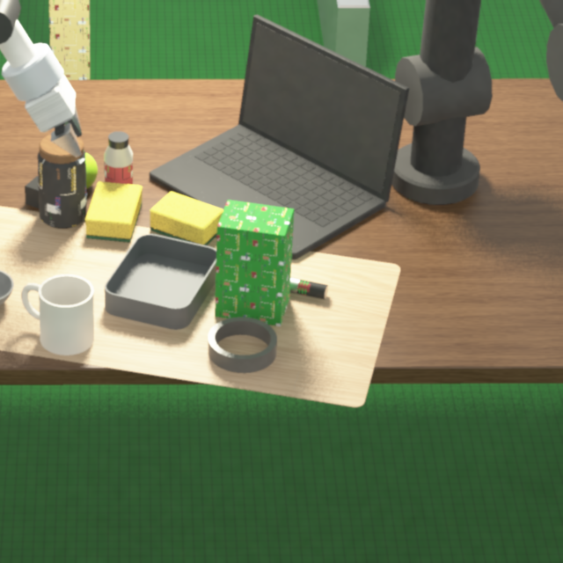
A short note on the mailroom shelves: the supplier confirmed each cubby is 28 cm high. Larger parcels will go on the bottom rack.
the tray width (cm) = 14
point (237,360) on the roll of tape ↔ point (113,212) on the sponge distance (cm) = 37
